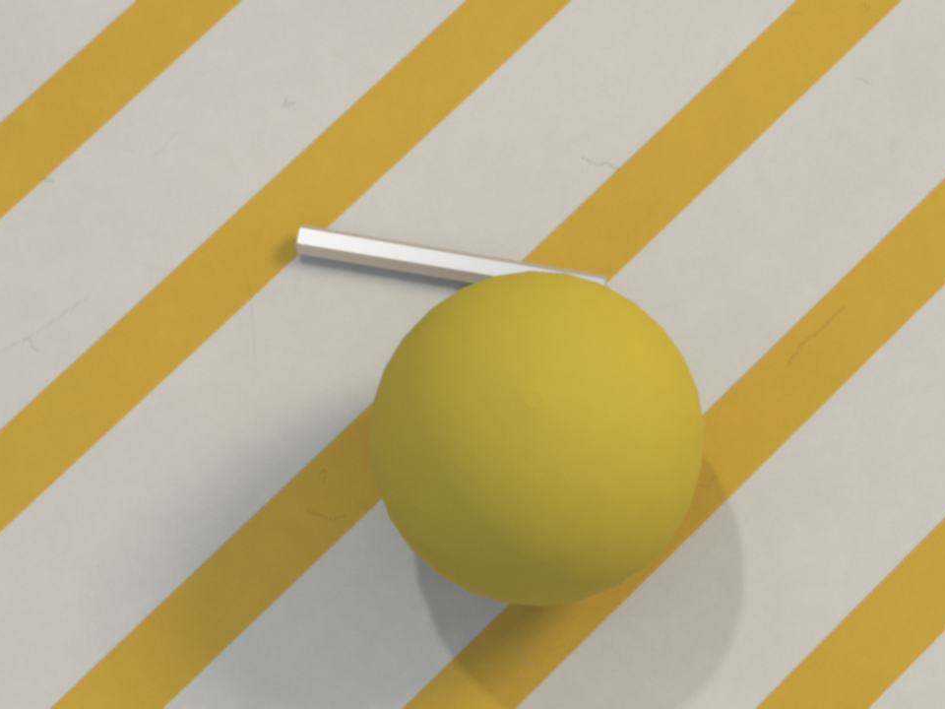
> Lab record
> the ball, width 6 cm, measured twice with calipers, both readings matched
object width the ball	6 cm.
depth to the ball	48 cm.
